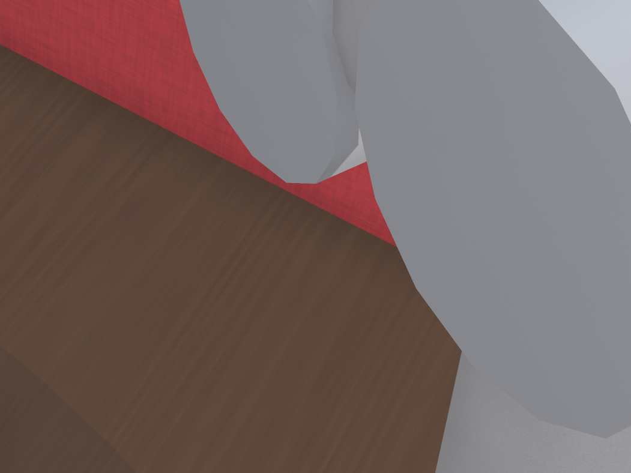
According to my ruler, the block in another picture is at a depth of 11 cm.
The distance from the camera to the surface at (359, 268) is 85 cm.
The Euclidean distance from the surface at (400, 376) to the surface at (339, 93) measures 42.2 cm.
